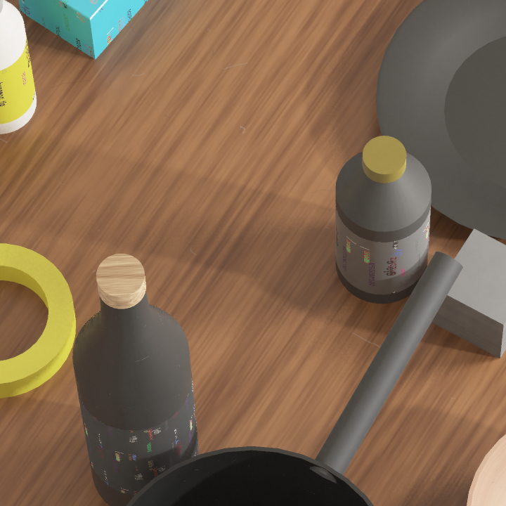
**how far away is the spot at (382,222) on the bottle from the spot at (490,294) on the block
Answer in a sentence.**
I'd say 0.1 meters.

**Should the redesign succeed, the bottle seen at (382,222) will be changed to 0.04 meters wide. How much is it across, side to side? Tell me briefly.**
About 0.07 meters across.

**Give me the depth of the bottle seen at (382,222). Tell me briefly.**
2.23 meters, roughly.

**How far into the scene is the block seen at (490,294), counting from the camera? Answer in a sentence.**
The camera is 2.28 meters from the block seen at (490,294).

